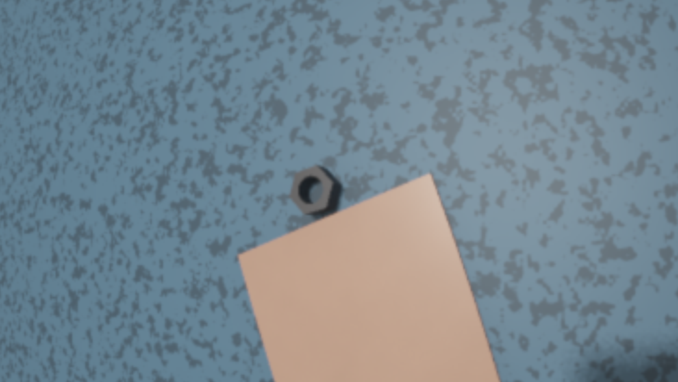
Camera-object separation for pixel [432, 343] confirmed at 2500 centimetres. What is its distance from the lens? Roughly 20.6 centimetres. The 2500 centimetres figure must have the wrong number or unit.
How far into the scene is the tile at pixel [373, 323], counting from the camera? 21.8 centimetres
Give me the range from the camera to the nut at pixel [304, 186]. 23.8 centimetres
